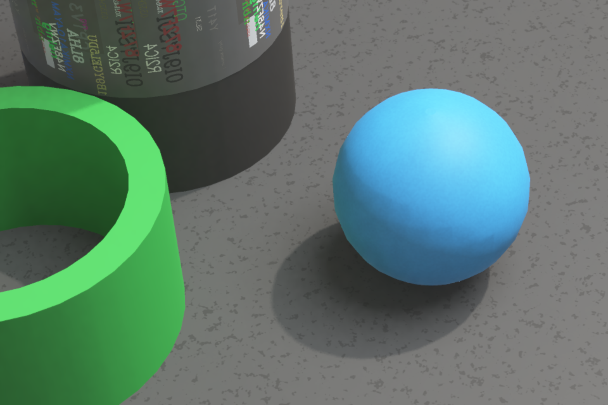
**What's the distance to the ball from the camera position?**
40.7 cm

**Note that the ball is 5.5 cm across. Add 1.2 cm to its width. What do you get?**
6.7 cm

